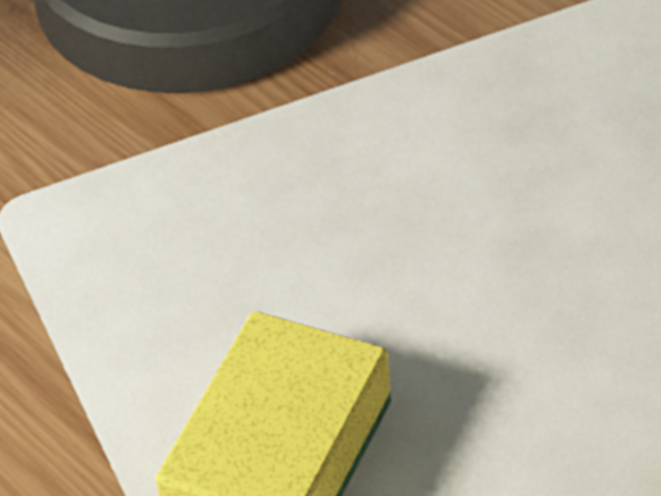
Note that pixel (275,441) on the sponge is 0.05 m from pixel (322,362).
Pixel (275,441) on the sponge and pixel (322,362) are 0.05 m apart.
